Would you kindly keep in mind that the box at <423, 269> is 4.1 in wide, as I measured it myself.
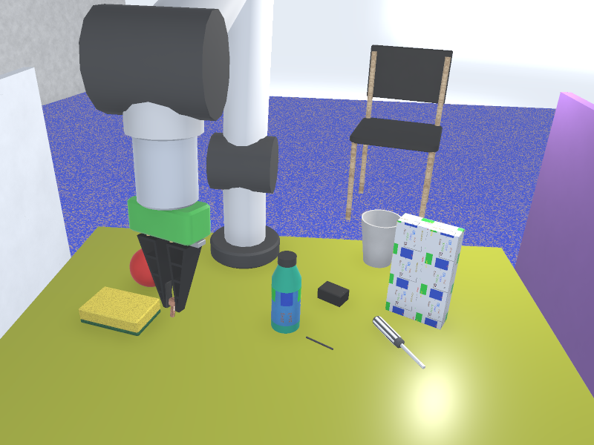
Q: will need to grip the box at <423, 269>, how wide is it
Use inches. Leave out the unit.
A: 4.1
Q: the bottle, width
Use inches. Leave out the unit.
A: 1.8
